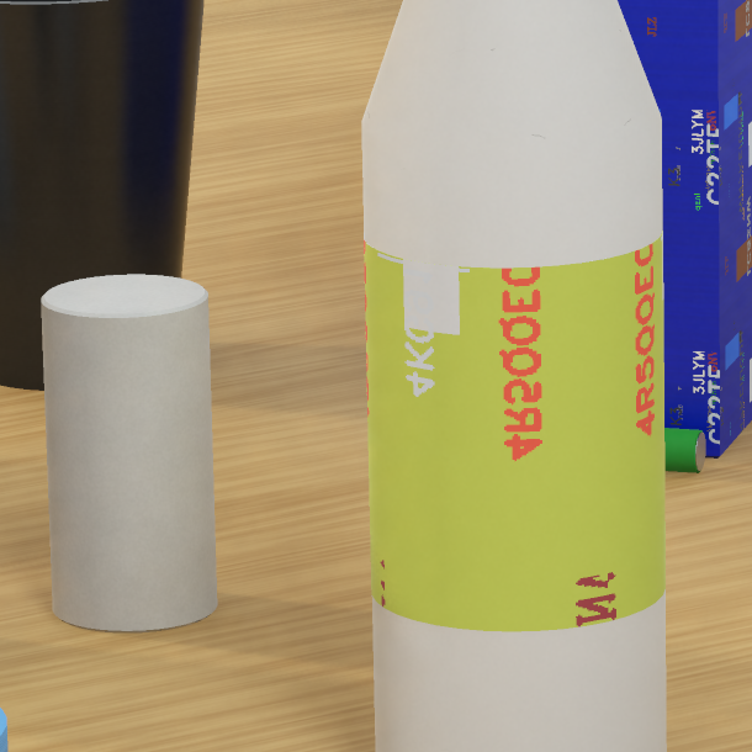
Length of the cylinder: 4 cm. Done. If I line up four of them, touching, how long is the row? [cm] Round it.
16
